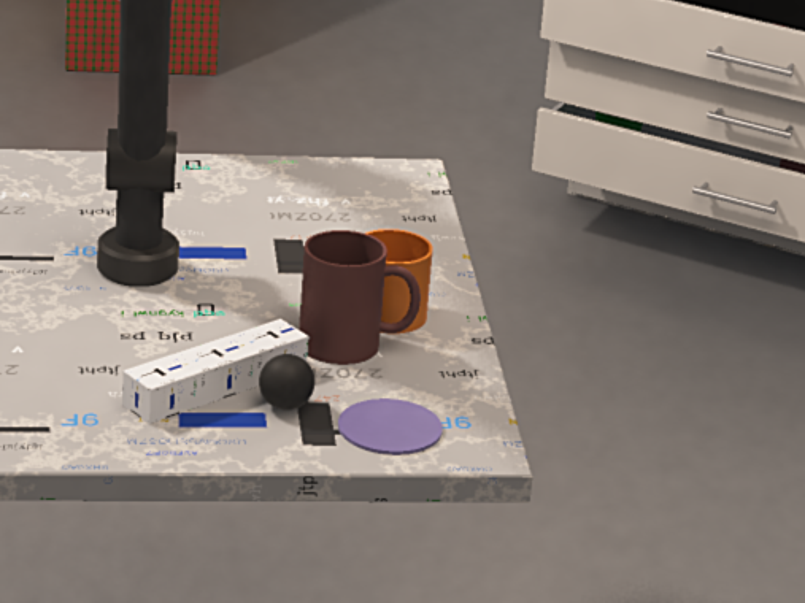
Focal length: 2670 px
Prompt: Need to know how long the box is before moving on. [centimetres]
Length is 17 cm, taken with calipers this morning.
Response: It's 17 cm long.

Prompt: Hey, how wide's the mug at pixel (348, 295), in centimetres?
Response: 10 cm wide.

